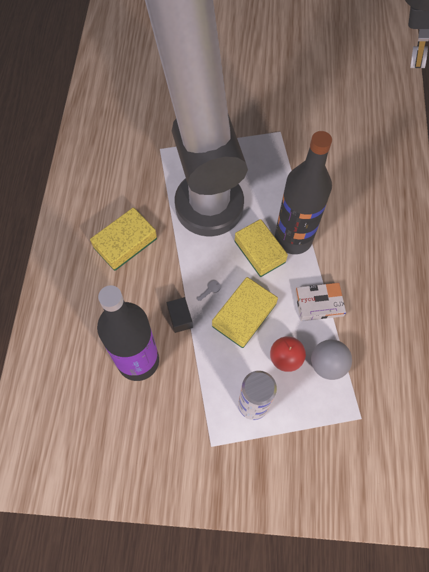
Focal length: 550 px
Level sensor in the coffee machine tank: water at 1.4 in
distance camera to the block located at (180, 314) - 38.9 in
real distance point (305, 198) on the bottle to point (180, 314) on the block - 11.8 in
